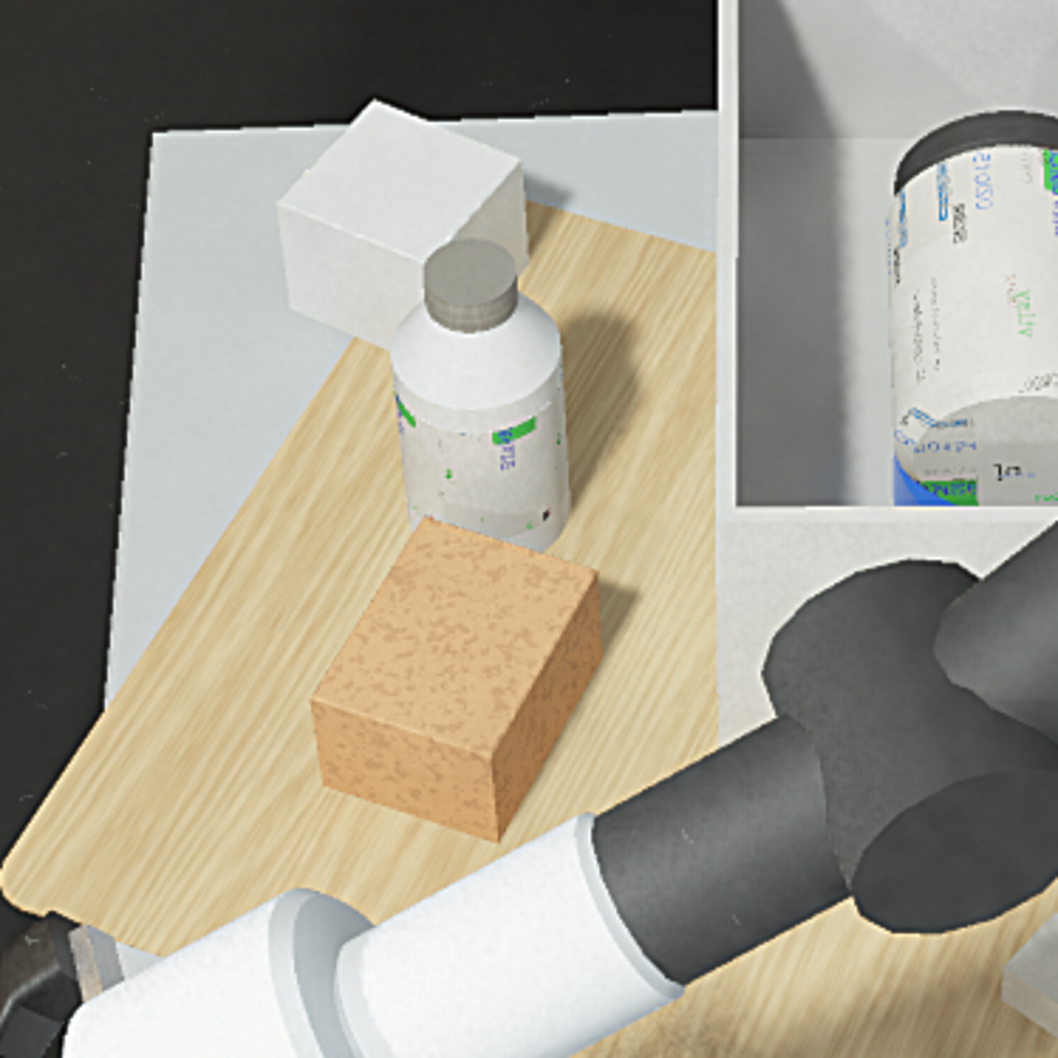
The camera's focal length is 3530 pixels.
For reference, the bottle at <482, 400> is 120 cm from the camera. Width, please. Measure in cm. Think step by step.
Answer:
Distance: about 120.0 cm (your figure)
Edge pixels: (397, 402), (560, 392)
Size in the image = sqrt((560 - 397)^2 + (402 - 392)^2) = 163 px
Physical size = distance * size in the image / focal length = 120.0 * 163 / 3530 = 5.5 cm
